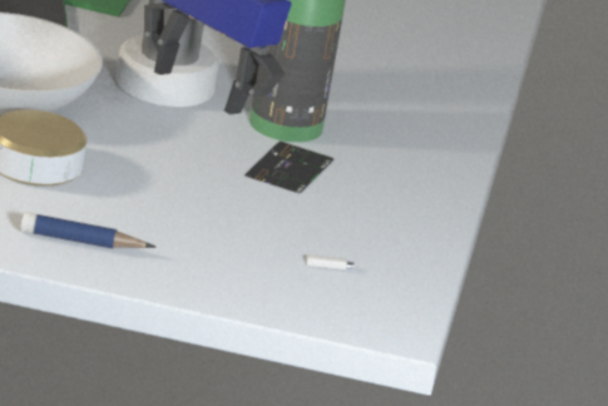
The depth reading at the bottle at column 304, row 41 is 387 centimetres.
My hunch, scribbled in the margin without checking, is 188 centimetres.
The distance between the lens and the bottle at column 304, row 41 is 387 centimetres.
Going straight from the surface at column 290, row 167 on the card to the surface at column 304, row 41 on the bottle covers 11 centimetres.
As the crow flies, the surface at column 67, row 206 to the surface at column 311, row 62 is 28 centimetres.
